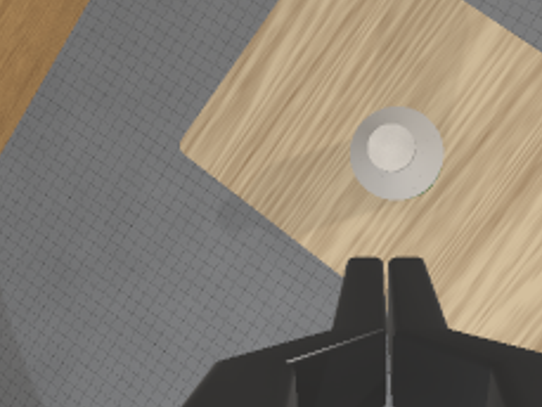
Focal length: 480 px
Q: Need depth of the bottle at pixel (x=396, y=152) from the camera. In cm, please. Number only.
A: 28.7
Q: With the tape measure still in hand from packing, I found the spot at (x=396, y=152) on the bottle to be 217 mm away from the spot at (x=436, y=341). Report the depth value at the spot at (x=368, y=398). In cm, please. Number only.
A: 8.3
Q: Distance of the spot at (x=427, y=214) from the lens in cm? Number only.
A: 39.8
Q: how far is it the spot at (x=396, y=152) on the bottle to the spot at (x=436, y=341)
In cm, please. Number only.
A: 21.7
